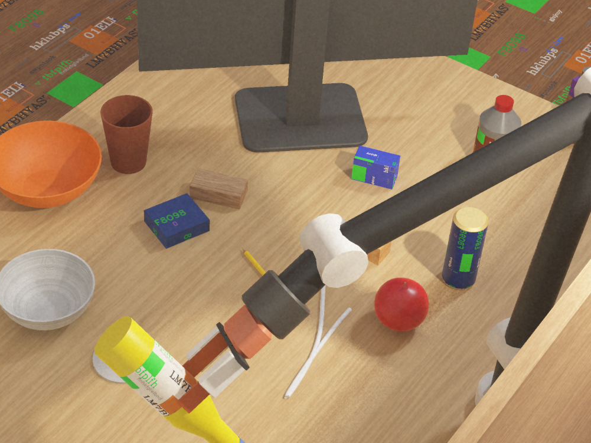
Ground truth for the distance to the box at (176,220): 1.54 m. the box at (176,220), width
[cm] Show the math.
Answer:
Distance from the camera = 154.0 cm, as given
Edges: (152, 230), (201, 210)
Apparent size = √((201 − 152)² + (230 − 210)²) = 53 px
Focal length ≈ 1330 px
Real size = distance from the camera × apparent size / focal length = 154.0 × 53 / 1330 = 6.1 cm
